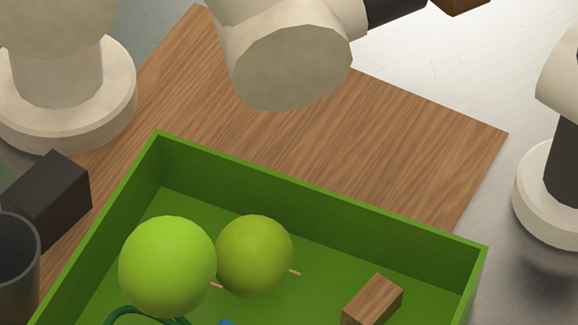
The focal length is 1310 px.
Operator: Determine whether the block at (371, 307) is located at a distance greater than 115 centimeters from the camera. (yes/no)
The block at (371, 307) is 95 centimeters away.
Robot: no
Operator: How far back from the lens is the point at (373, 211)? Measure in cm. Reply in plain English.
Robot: Relative to the camera, the point at (373, 211) sits at a depth of 95 centimeters.
